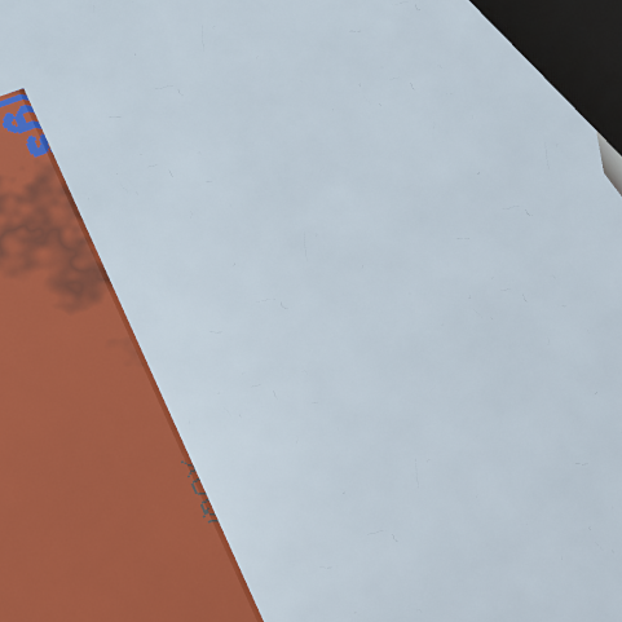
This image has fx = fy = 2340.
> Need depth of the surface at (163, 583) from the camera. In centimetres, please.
68.2 centimetres
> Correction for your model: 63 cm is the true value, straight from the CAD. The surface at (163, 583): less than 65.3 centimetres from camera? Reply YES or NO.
YES
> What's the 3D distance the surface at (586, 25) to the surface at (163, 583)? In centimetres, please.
39.5 centimetres
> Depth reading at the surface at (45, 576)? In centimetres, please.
63.1 centimetres
